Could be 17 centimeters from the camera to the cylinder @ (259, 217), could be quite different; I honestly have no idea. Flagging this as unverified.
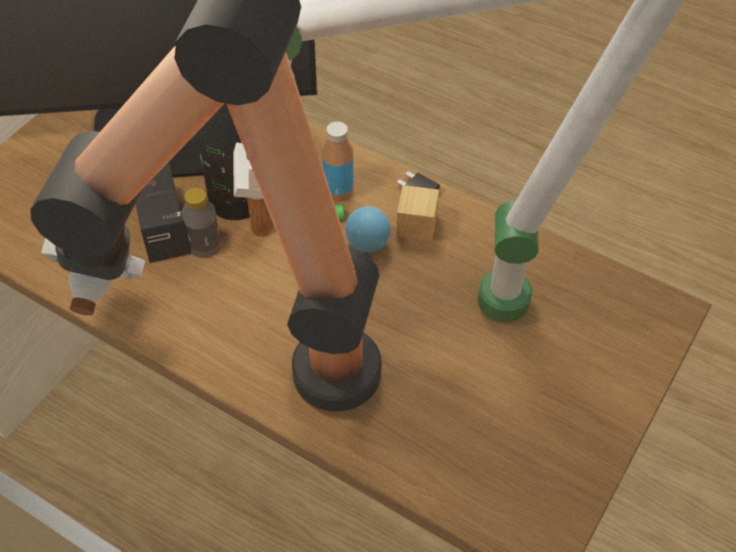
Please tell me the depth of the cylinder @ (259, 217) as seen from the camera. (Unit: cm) approximately 146.8 centimeters
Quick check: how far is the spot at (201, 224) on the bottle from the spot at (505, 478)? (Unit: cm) approximately 54.7 centimeters
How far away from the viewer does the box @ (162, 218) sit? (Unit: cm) approximately 142.4 centimeters
